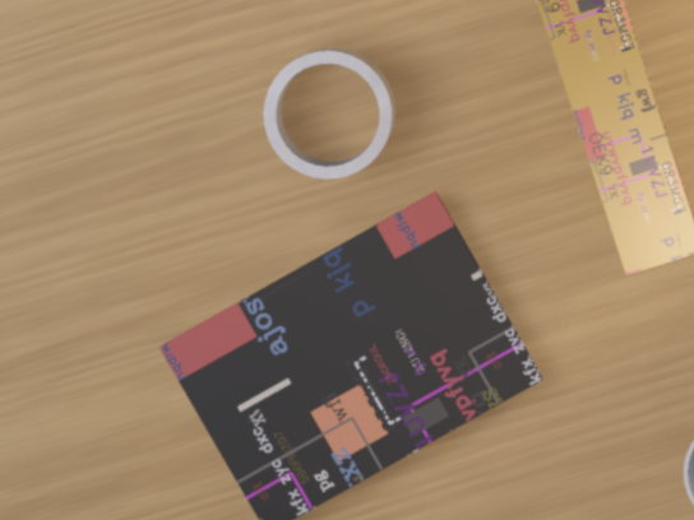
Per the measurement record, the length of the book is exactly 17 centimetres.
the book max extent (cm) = 17
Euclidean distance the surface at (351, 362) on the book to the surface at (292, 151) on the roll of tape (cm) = 12
